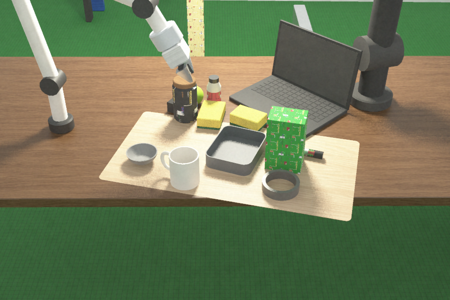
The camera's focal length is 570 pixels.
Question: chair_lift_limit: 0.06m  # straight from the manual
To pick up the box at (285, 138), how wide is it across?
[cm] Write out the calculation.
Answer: Depth ≈ 141.3 cm
Endpoints: (266, 137), (304, 142)
Size in pixels = √((304 − 266)² + (142 − 137)²) = 38 px
Actual size = depth × size in pixels ÷ focal length = 141.3 × 38 ÷ 570 = 9.4 cm
